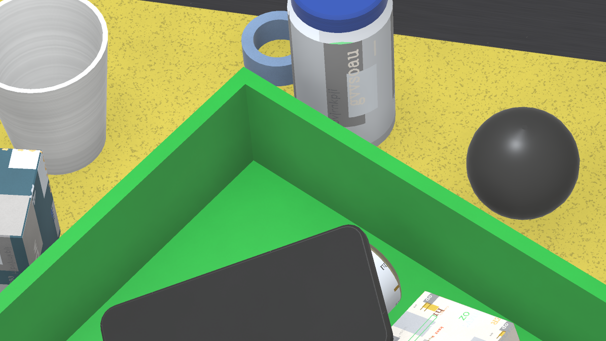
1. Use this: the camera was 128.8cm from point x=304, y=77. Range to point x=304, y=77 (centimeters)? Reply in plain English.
128.8cm from the camera.
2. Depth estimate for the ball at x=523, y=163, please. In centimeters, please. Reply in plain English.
That's 125.1cm.
